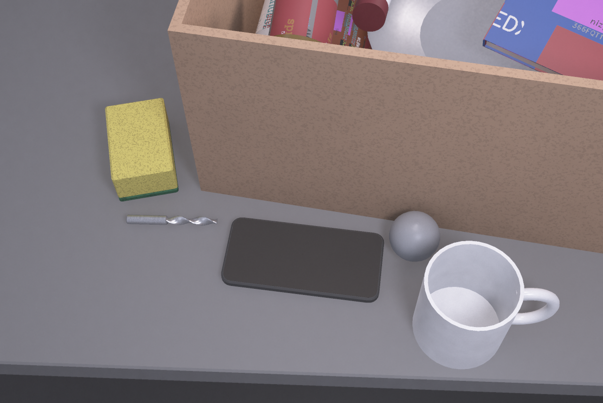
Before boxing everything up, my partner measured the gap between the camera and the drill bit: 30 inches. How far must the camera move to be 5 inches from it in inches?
25 inches.
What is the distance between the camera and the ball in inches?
About 28 inches.
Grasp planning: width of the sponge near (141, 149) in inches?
About 2.4 inches.
